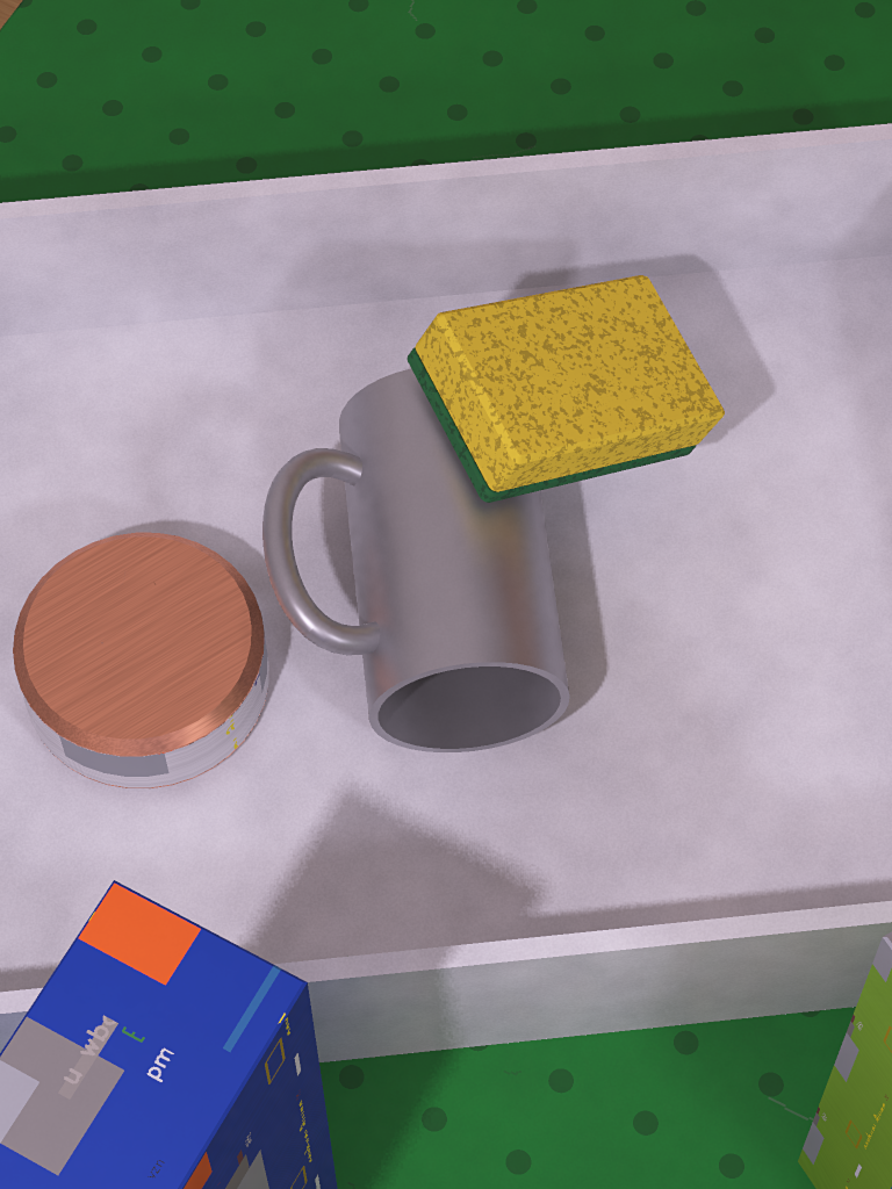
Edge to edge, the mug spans 11.9 cm.
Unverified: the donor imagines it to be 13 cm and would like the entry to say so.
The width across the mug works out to 11.9 cm.
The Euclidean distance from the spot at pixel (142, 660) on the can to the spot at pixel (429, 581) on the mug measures 10.2 cm.
